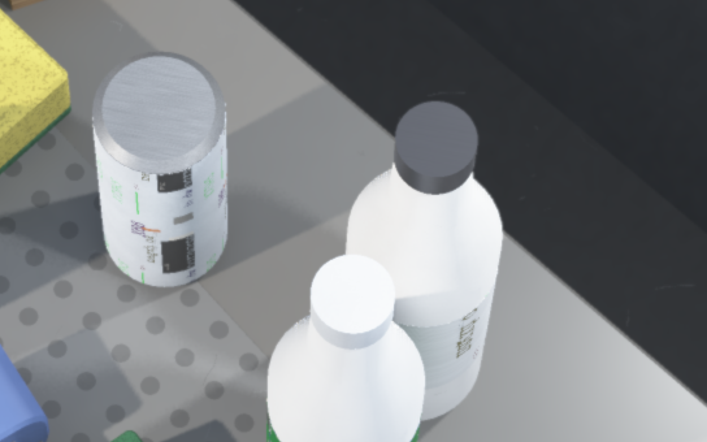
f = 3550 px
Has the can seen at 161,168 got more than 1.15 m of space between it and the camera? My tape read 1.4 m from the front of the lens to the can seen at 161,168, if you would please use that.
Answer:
yep
